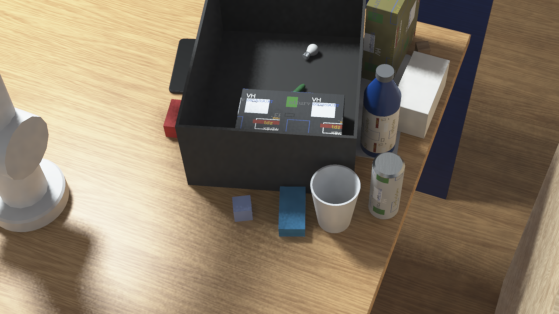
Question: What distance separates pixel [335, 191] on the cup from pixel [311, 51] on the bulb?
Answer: Roughly 0.36 meters.

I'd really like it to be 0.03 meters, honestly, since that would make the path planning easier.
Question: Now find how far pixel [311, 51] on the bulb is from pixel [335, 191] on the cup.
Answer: Roughly 0.36 meters.

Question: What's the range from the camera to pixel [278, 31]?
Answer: Roughly 1.68 meters.

